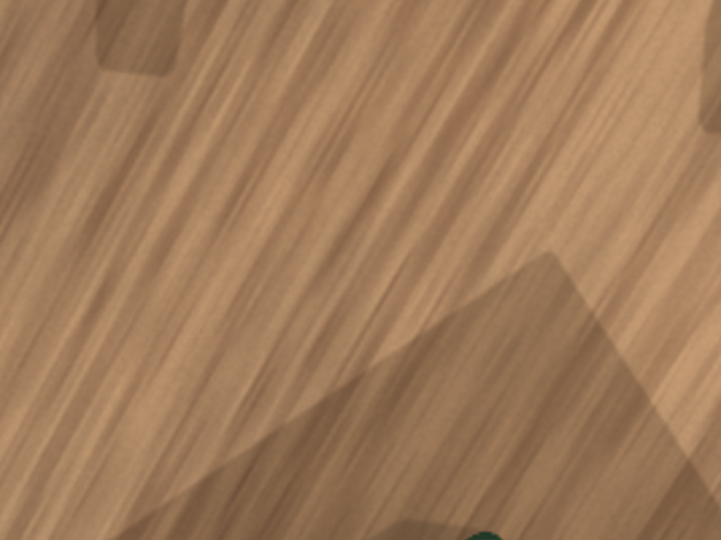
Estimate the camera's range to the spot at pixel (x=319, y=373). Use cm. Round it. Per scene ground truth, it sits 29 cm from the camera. 29 cm
